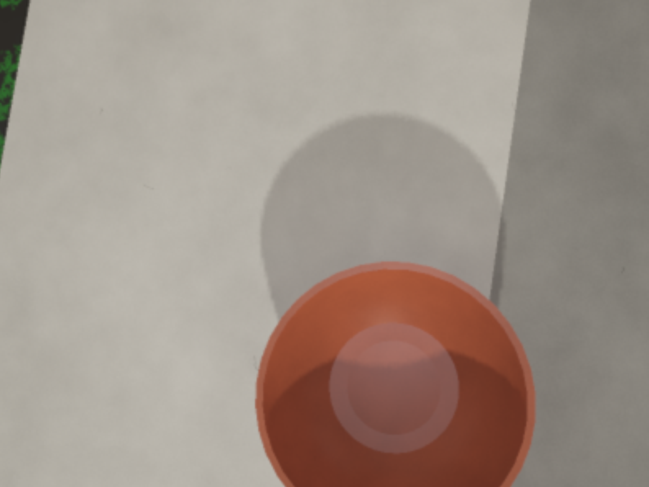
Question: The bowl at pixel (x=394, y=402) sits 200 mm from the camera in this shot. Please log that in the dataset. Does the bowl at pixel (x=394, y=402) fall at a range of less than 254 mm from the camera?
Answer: Yes

